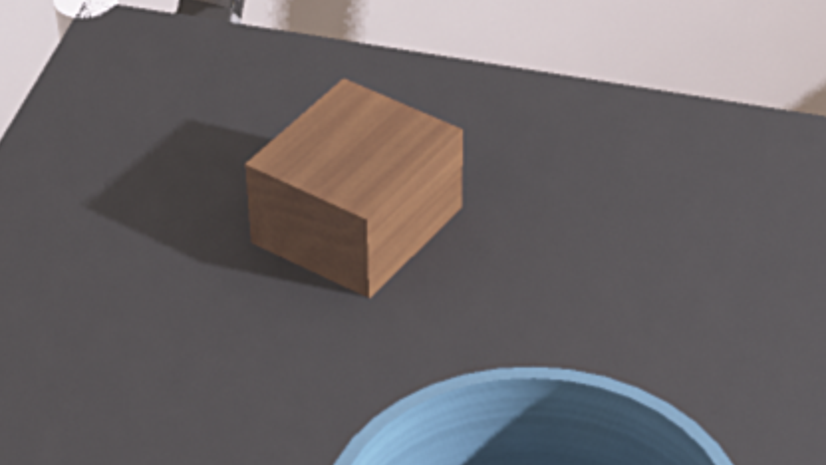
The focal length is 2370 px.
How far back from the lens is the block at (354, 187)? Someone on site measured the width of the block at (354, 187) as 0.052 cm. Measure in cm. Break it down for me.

0.052 cm can't be right, so I'll go by the picture.
Physical size ≈ 5.2 cm
Endpoints: (269, 145), (441, 226)
Apparent size = √((441 - 269)² + (226 - 145)²) = 190 px
Distance = focal length × physical size / apparent size = 2370 × 5.2 / 190 = 64.9 cm
